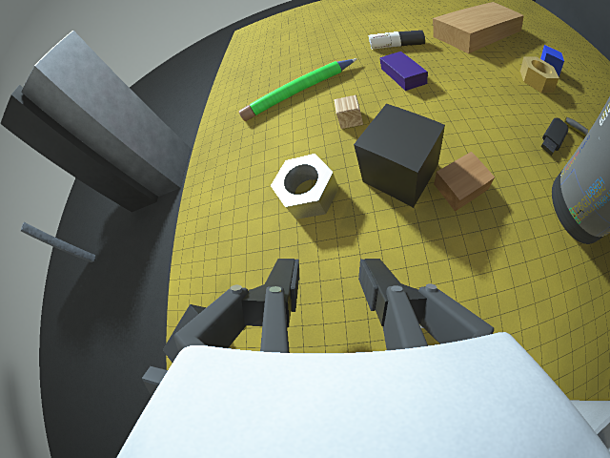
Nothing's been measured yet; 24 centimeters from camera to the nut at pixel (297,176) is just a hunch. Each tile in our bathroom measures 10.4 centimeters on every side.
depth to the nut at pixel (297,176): 18.5 centimeters
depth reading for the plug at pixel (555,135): 12.6 centimeters
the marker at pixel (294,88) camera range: 23 centimeters
